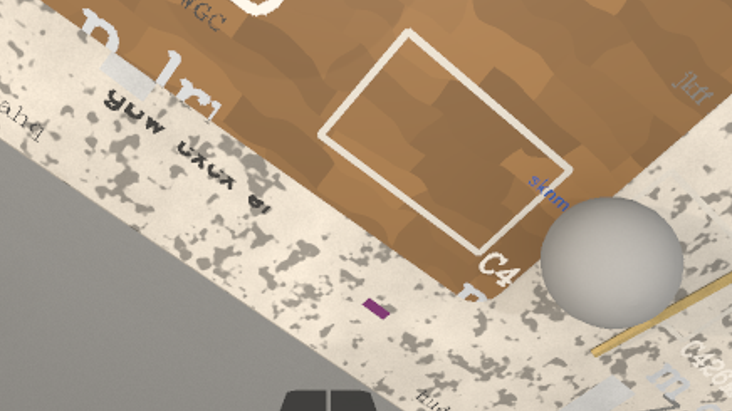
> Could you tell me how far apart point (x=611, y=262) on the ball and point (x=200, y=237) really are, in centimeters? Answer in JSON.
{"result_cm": 13.8}
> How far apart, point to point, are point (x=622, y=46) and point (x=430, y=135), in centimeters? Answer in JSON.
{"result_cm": 6.3}
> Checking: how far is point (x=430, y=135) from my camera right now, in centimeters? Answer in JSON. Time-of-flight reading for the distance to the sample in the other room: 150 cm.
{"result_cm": 20.8}
